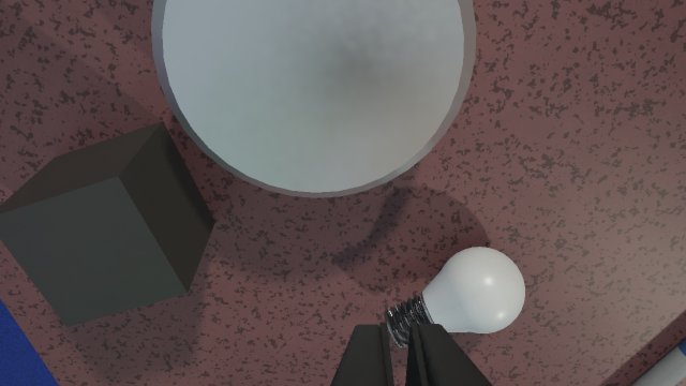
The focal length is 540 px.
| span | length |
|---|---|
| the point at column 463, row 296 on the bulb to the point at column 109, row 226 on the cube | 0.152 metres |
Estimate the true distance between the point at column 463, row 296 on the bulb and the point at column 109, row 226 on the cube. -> 0.152 metres
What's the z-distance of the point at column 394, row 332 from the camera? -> around 0.263 metres
